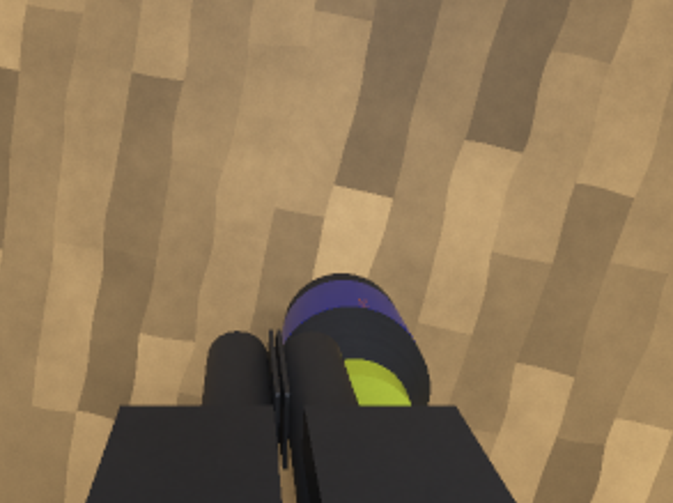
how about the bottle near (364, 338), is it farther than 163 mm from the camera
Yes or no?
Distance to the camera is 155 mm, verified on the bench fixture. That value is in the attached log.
No
